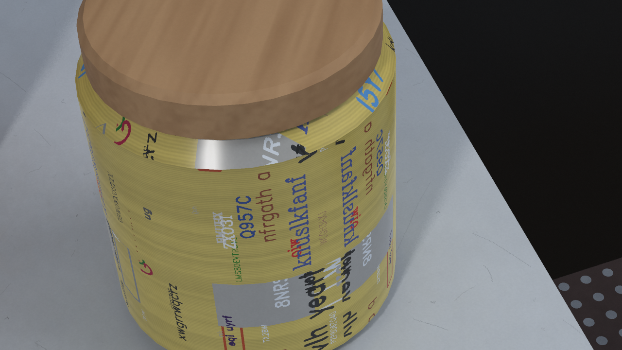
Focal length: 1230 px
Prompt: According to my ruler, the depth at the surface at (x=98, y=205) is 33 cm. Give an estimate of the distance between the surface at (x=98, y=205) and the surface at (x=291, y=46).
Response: 10.9 cm

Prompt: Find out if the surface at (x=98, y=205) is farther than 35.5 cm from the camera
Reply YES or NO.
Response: NO

